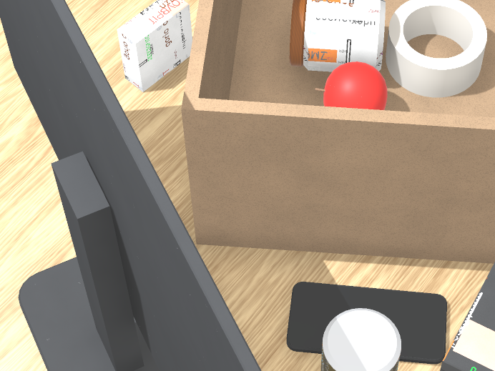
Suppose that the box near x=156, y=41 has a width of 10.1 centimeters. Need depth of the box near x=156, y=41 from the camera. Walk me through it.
Actual size ≈ 10.1 cm, as given
Opposite edges: (123, 65), (190, 14)
Apparent size = sqrt((190 - 123)^2 + (65 - 14)^2) = 84 px
Focal length ≈ 1200 px
Distance = focal length * actual size / apparent size = 1200 * 10.1 / 84 = 144.3 cm
